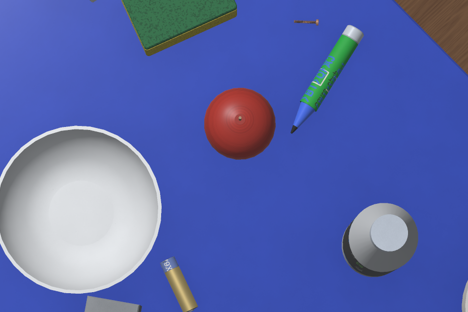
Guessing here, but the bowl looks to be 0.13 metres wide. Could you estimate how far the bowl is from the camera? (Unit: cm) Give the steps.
Real span ≈ 14.7 cm
Opposite edges: (2, 247), (152, 172)
Span in pixels = √((152 - 2)² + (247 - 172)²) = 168 px
Focal length ≈ 1750 px
Depth = focal length · real span / span in pixels = 1750 · 14.7 / 168 = 153.1 cm
